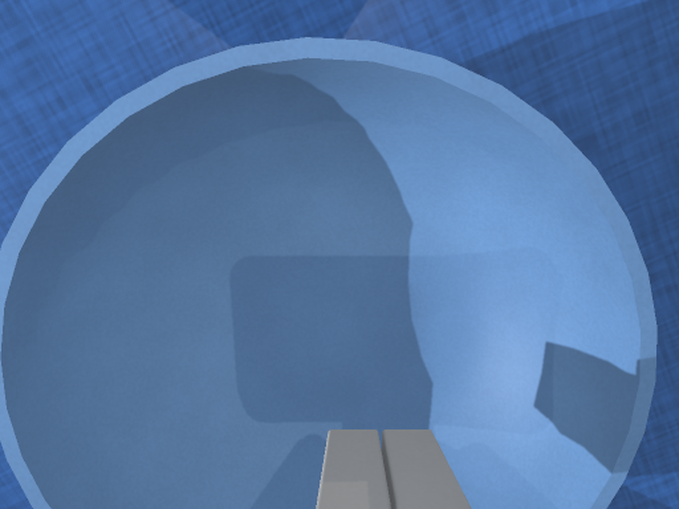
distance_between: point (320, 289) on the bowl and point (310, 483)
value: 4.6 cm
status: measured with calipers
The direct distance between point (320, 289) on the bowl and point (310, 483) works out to 4.6 cm.
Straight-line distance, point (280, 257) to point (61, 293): 4.3 cm.
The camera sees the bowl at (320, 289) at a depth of 11 cm.
